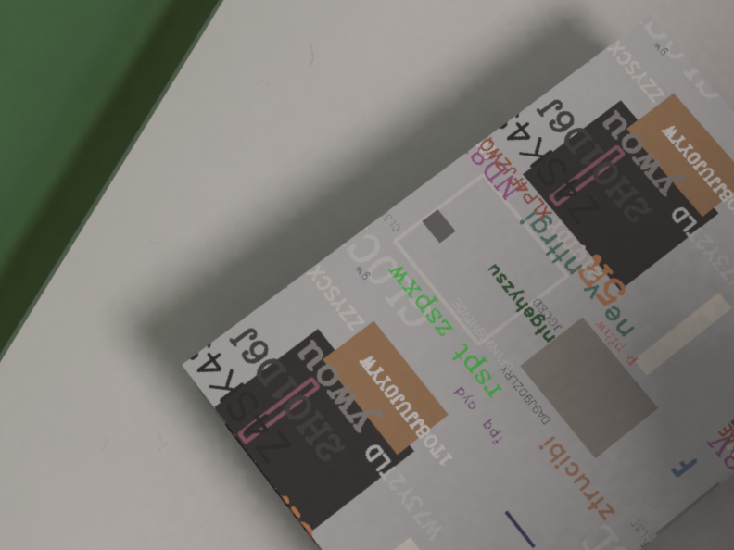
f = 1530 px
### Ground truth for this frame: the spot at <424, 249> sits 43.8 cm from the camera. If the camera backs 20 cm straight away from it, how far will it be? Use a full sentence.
That would be 63.8 cm.

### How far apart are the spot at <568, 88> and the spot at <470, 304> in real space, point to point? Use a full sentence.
Between the spot at <568, 88> and the spot at <470, 304>, the distance is 7.2 cm.

